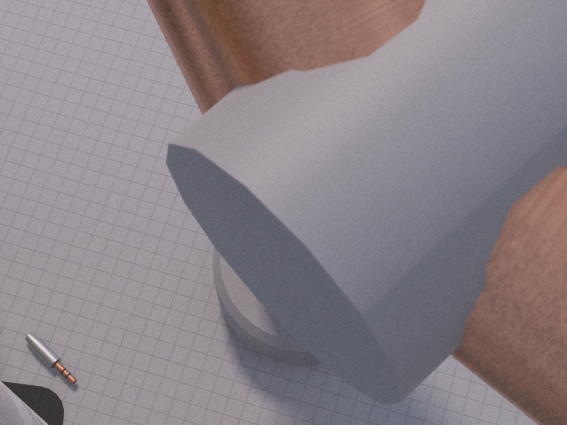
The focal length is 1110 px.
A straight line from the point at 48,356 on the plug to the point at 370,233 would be 0.39 m long.
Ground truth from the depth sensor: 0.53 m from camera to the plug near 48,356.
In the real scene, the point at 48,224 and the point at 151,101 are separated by 0.08 m, point to point.
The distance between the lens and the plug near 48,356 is 0.53 m.
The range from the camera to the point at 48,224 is 0.56 m.
